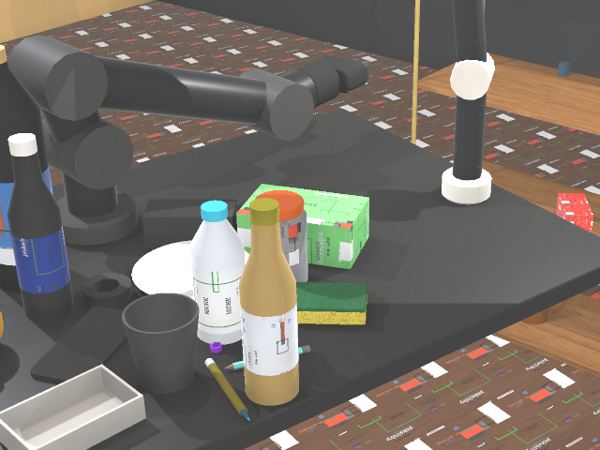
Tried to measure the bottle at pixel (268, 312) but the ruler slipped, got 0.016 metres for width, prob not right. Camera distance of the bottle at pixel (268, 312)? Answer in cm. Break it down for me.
Physical size ≈ 5.9 cm
Edges: (240, 303), (297, 300)
Size in the image = √((297 - 240)² + (303 - 300)²) = 57 px
Focal length ≈ 1030 px
Depth = focal length · physical size / size in the image = 1030 · 5.9 / 57 = 106.6 cm
